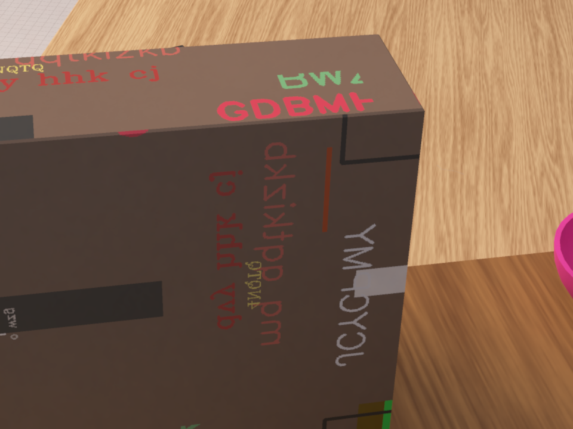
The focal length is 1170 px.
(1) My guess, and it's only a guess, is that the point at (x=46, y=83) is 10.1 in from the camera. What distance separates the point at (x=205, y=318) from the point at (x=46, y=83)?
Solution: ~4.2 in
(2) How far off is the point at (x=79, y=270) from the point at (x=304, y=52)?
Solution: ~4.6 in
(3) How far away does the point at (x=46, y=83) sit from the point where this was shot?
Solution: ~16.4 in
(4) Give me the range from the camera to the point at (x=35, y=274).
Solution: ~16.4 in
